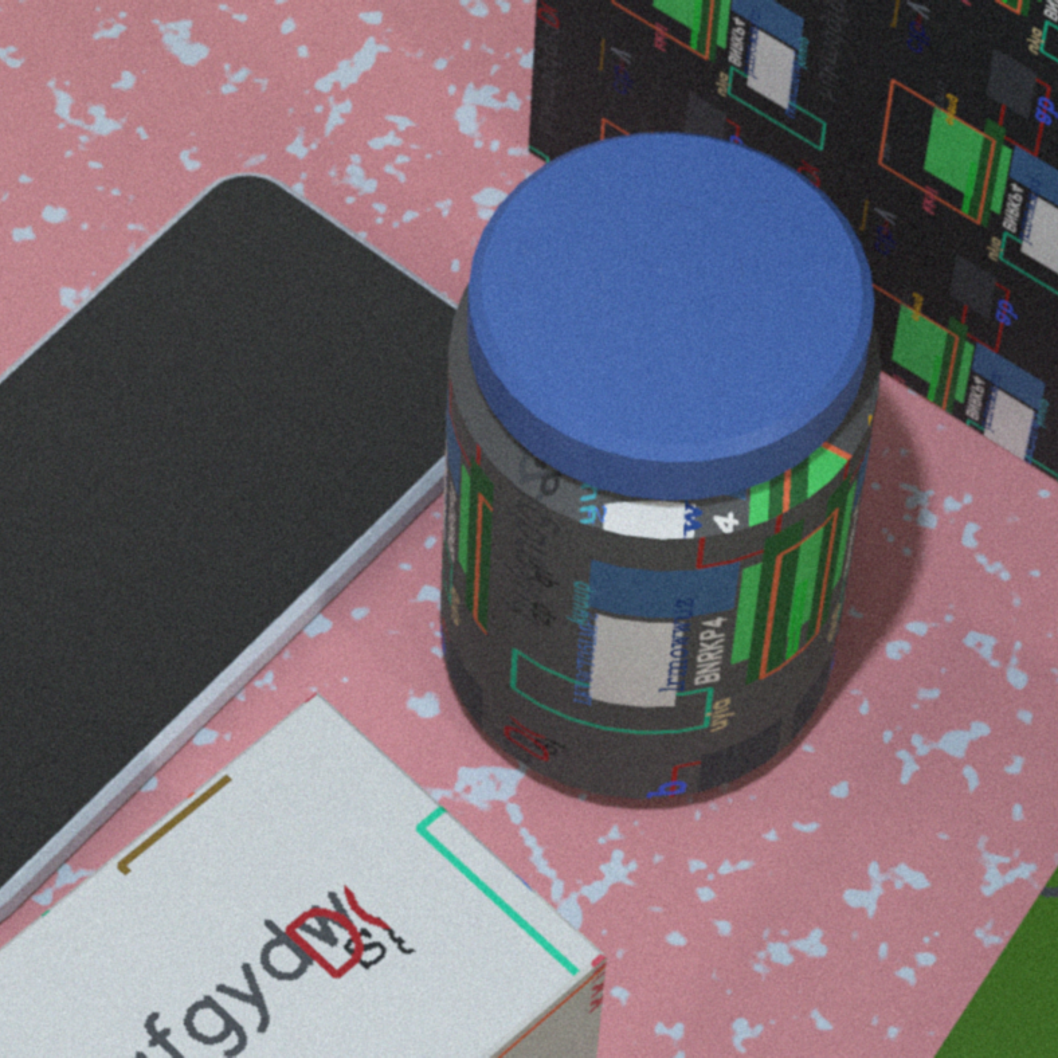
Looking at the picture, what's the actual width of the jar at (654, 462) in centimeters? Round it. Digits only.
7
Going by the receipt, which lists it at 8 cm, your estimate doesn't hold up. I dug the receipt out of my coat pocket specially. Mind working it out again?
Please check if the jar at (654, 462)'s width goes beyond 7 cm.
yes
